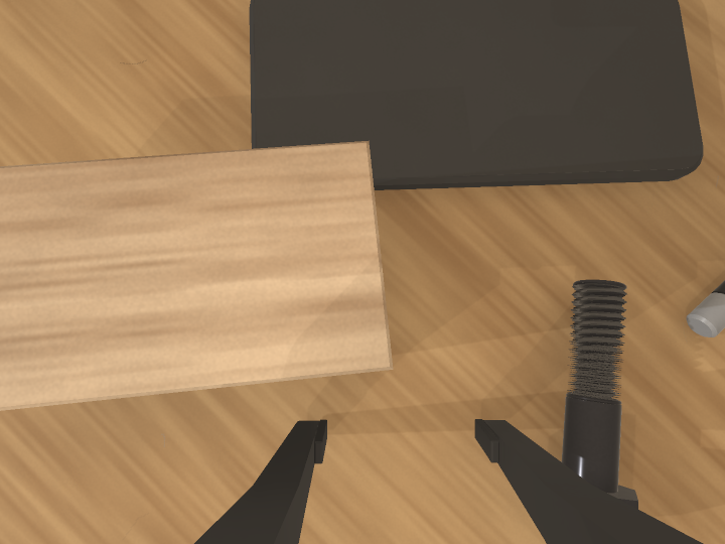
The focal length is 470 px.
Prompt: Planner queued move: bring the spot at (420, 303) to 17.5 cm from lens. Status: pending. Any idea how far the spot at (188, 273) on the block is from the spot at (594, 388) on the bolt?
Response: 11.9 cm

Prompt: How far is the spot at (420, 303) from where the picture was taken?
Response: 15.8 cm

